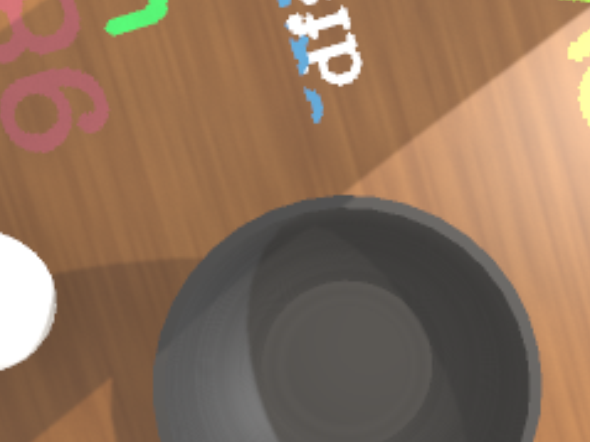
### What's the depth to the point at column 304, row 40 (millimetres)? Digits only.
219

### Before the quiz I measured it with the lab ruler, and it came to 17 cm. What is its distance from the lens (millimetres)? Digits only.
170

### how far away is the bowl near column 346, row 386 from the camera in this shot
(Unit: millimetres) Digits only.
164

